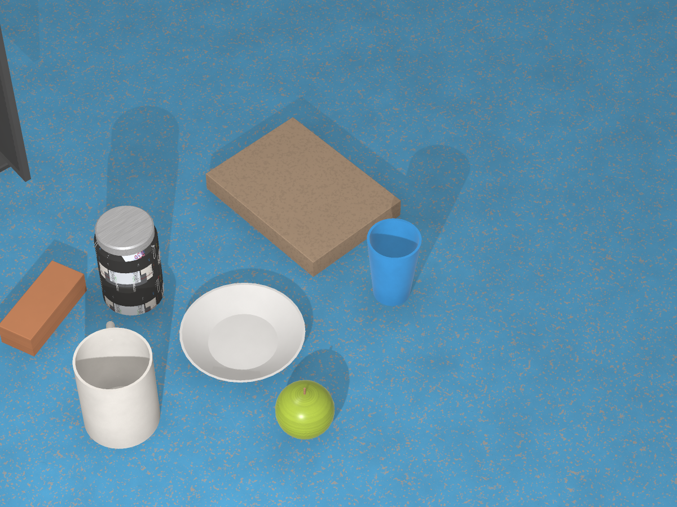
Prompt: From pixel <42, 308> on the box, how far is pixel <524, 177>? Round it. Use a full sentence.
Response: A string stretched from pixel <42, 308> on the box to pixel <524, 177> would measure 0.6 meters.

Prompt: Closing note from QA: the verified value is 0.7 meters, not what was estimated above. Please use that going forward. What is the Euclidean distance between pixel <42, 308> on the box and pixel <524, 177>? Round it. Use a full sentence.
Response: Measured in 3D, the distance from pixel <42, 308> on the box to pixel <524, 177> is 0.7 meters.

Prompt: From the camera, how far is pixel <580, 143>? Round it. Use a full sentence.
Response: The z-distance from the camera to pixel <580, 143> is 2.4 meters.

